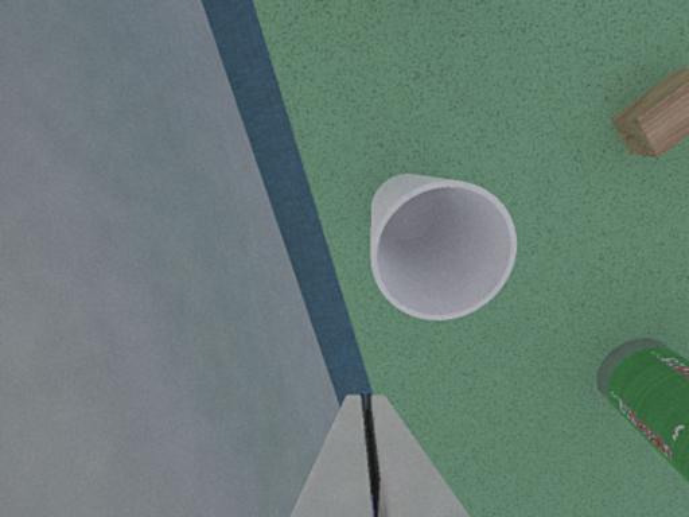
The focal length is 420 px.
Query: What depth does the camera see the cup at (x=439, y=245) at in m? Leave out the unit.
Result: 0.292
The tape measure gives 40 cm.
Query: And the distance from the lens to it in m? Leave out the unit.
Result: 0.4
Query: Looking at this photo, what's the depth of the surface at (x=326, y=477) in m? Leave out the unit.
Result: 0.123
